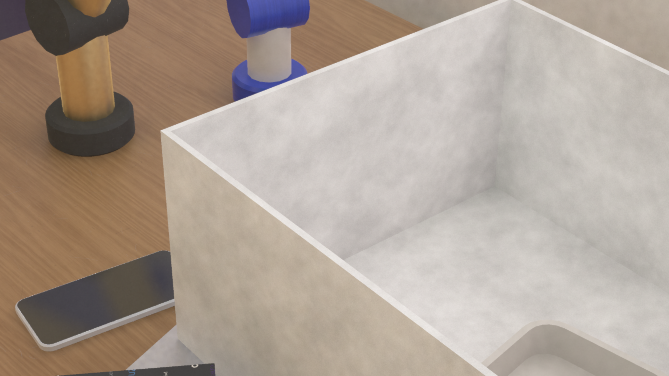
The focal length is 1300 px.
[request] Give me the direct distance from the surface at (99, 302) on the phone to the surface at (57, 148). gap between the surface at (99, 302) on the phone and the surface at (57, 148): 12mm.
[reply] It looks closer to 282mm, so I'd double-check that 12mm.
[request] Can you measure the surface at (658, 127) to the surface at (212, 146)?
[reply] 398mm.
